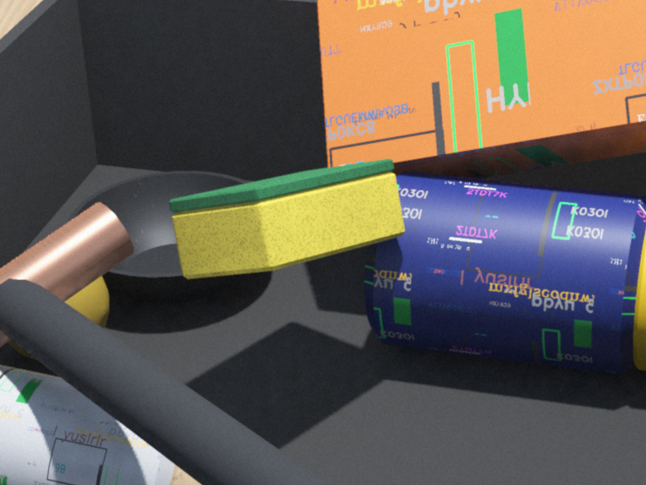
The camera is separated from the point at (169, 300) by 90.1 cm.
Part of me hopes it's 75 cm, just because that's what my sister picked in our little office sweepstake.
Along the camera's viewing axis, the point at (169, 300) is 90.1 cm out.
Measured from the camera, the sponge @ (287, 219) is 75.9 cm away.
